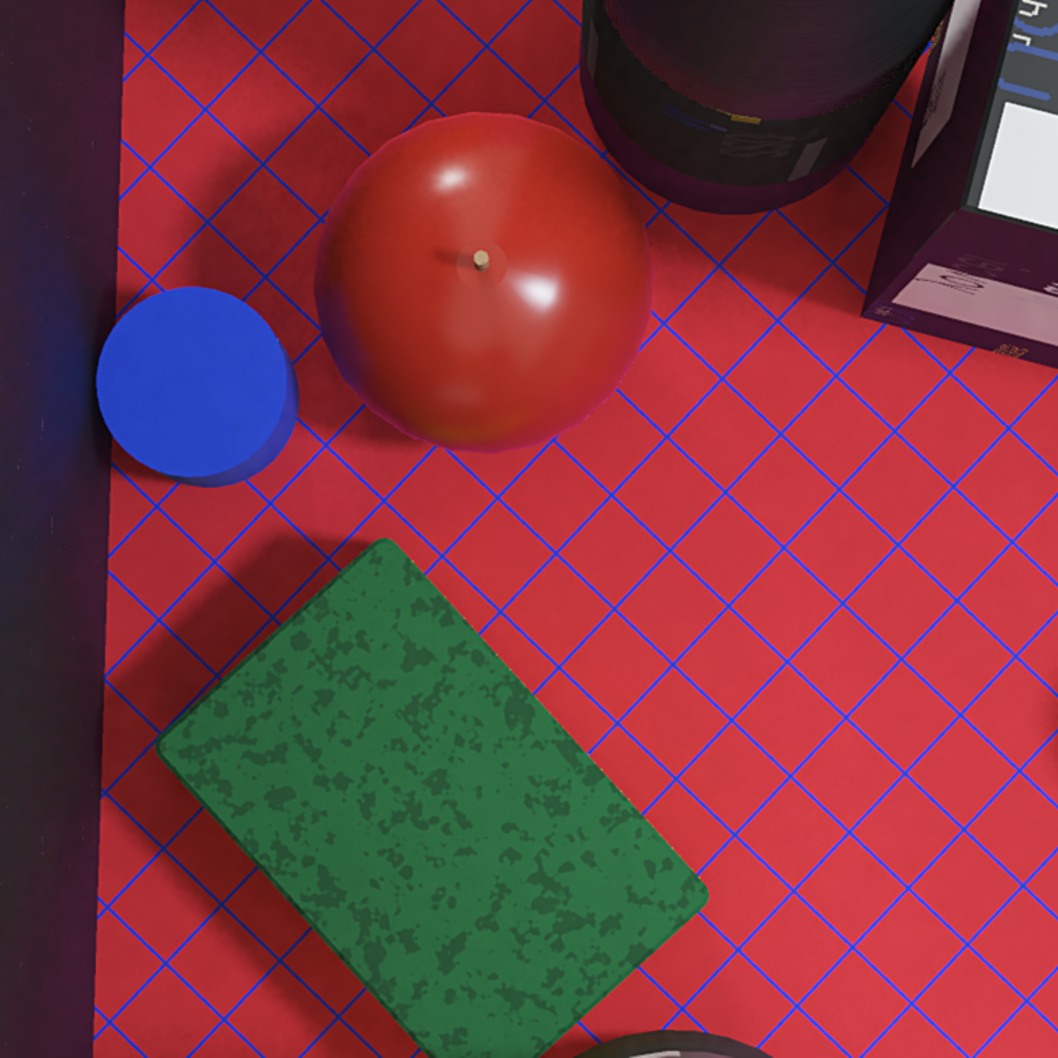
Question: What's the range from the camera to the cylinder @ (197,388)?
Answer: 0.638m

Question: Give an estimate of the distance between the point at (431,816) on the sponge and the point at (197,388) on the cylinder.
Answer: 0.089m

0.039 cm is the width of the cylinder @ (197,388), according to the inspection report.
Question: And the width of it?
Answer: That 0.039 cm doesn't fit this picture. I'd estimate 0.039m.

